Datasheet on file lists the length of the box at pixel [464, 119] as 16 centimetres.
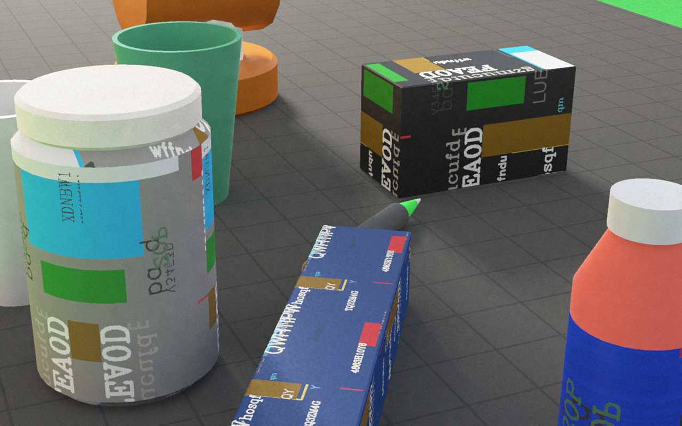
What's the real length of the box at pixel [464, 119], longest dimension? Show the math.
Real size = 16.0 cm (from the question)
So the length is 16.0 cm.
